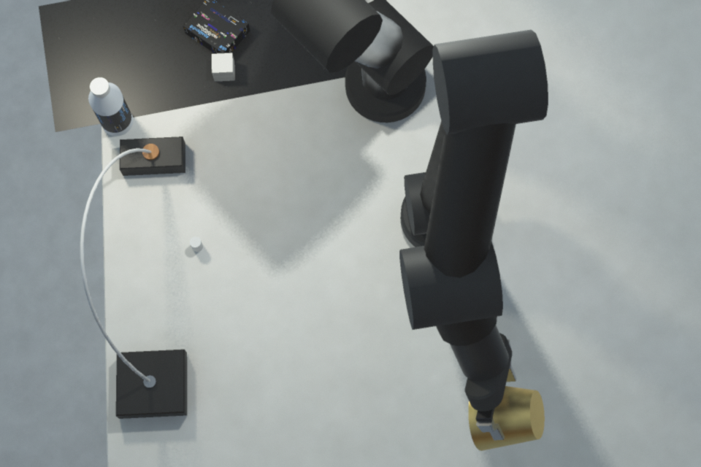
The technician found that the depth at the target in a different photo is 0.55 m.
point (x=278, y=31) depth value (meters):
2.1
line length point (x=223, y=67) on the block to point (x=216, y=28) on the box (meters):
0.08
